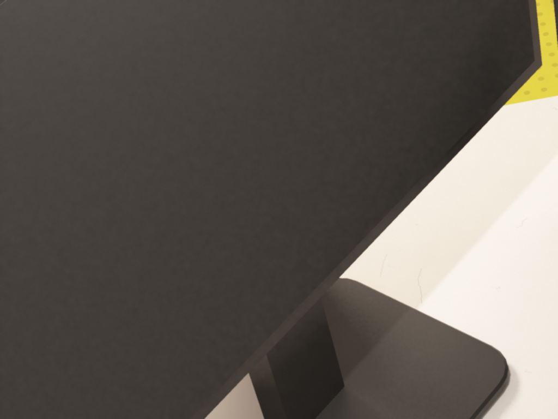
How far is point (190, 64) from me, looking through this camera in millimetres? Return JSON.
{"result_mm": 771}
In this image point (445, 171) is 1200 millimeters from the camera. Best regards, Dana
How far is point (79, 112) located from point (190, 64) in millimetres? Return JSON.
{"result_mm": 78}
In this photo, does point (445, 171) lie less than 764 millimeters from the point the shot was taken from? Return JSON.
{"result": false}
